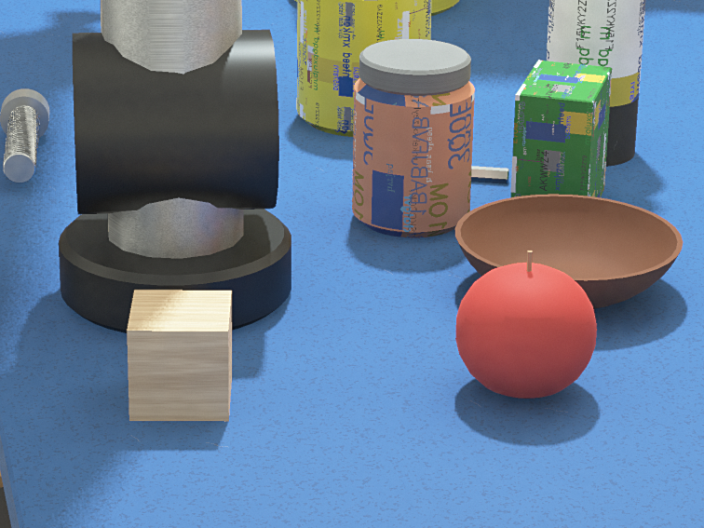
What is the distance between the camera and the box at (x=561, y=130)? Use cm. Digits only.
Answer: 122.9
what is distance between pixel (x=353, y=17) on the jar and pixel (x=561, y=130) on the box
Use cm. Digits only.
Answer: 19.1
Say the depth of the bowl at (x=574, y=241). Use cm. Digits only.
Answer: 120.4
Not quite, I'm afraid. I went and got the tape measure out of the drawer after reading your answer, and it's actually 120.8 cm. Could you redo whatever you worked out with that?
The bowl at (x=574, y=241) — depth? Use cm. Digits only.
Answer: 120.8
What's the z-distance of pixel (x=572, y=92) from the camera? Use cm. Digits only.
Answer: 123.6
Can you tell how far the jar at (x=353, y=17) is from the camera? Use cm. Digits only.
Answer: 135.9
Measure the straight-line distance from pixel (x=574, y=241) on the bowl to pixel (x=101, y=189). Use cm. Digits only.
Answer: 28.1
